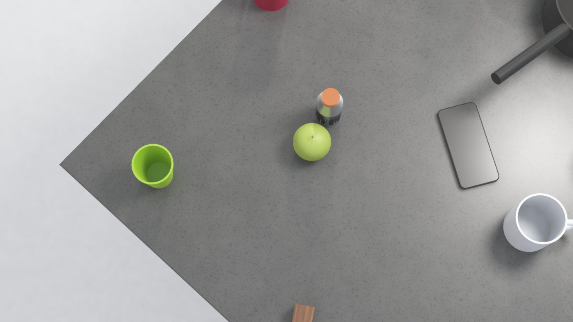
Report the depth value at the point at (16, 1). ~2.49 meters
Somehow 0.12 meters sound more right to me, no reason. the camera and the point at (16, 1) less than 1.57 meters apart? no
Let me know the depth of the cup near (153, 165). ~1.56 meters
